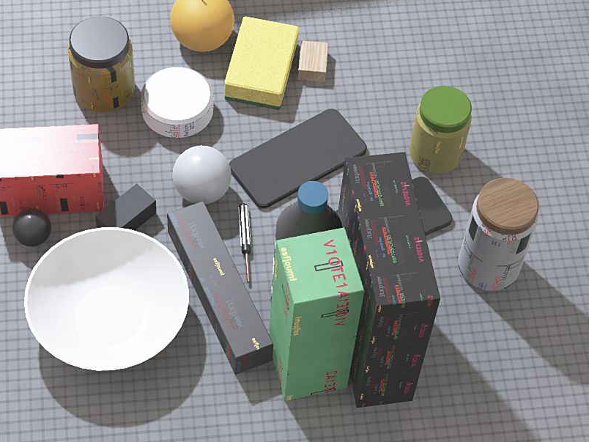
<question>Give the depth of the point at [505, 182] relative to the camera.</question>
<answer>about 5.1 feet</answer>
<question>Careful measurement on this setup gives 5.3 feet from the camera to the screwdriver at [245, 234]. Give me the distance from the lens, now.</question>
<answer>5.3 feet</answer>
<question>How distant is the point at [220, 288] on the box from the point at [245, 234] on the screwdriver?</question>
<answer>about 0.3 feet</answer>
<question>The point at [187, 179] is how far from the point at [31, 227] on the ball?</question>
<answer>about 0.6 feet</answer>
